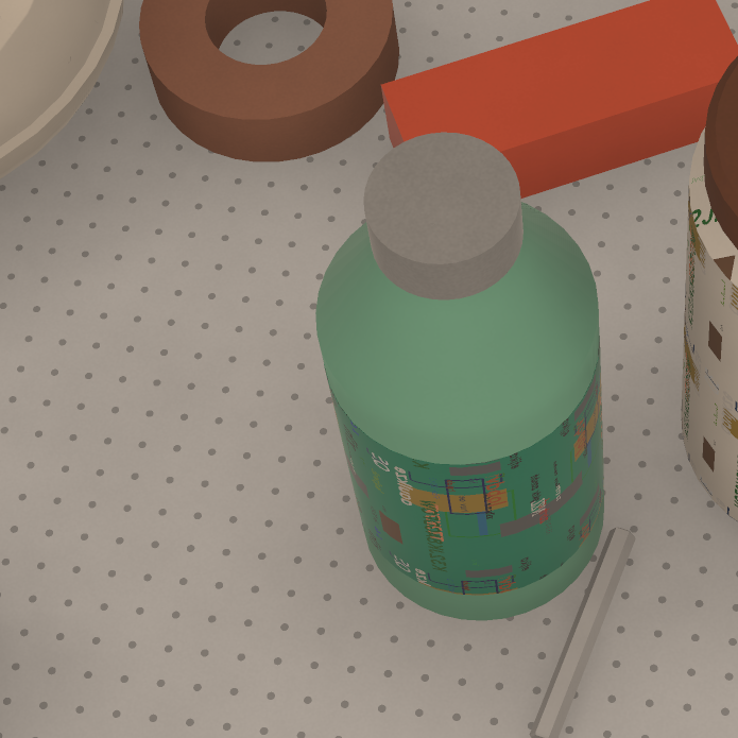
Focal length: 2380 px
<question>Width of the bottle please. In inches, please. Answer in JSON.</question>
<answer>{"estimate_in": 2.2}</answer>
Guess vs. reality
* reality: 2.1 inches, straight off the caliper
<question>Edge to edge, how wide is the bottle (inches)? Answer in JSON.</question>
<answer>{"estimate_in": 2.1}</answer>
